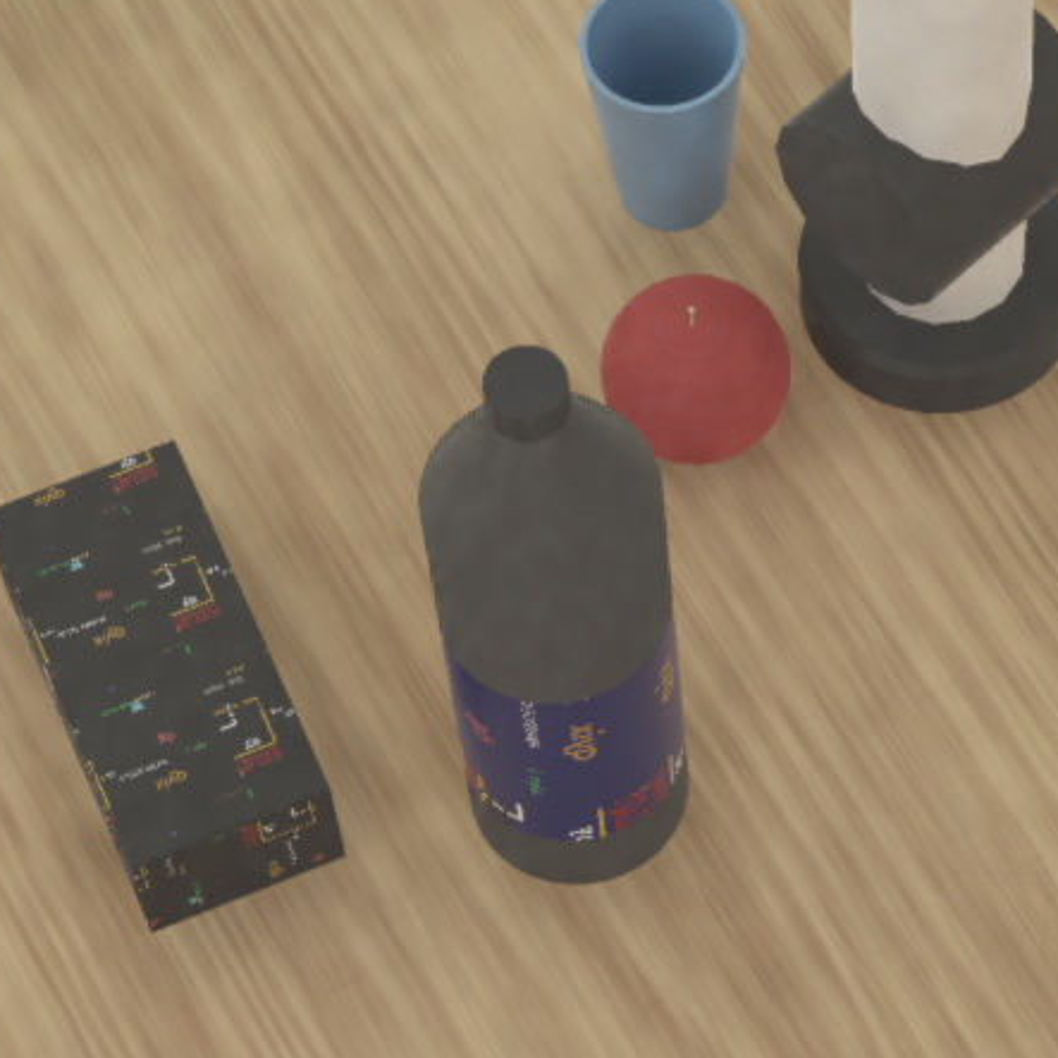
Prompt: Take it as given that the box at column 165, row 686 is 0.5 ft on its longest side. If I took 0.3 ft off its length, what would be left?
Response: 0.2 ft

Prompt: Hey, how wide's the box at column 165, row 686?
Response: 0.2 ft

